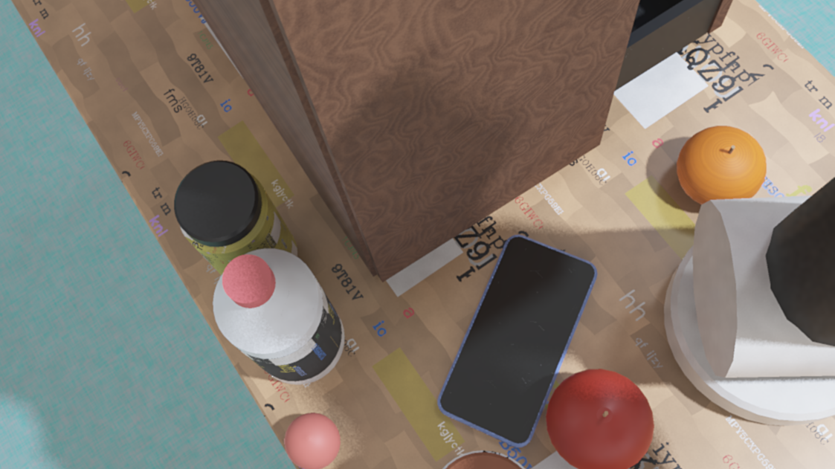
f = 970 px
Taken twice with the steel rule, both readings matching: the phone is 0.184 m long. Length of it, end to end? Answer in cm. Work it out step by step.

Actual span = 18.4 cm (given)
Answer: 18.4 cm
